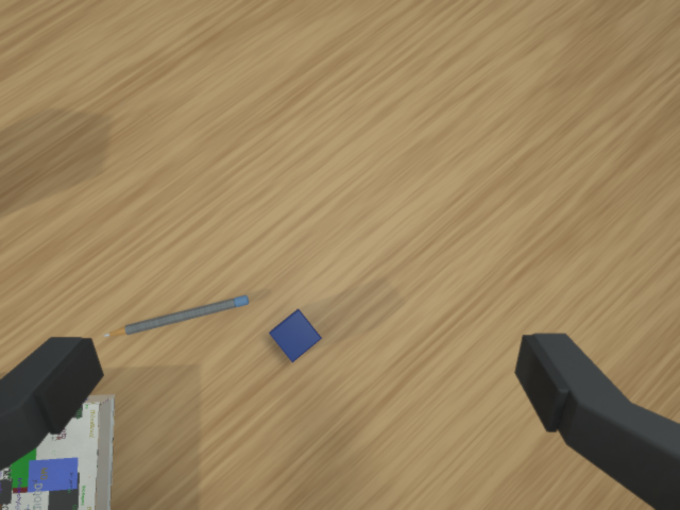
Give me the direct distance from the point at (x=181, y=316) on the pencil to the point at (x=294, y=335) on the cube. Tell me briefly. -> roughly 8.3 centimeters
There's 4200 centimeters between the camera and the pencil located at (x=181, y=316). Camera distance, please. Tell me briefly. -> About 29.4 centimeters, going by the photo. Is 4200 centimeters a typo?
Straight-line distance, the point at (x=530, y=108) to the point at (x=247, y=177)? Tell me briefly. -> That's roughly 24.8 centimeters.
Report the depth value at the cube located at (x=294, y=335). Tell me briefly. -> Estimated at 28.4 centimeters.
